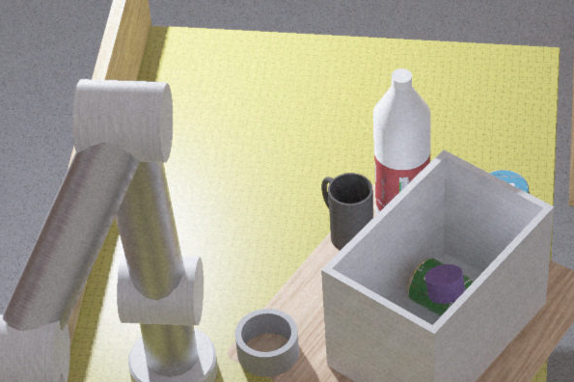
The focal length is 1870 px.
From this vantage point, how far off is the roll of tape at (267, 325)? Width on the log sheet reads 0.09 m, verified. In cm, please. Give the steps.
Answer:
Physical size = 9.0 cm (from the question)
Endpoints: (235, 342), (298, 342)
Apparent size = 298 - 235 = 63 px
Depth = focal length * physical size / apparent size = 1870 * 9.0 / 63 = 267.1 cm
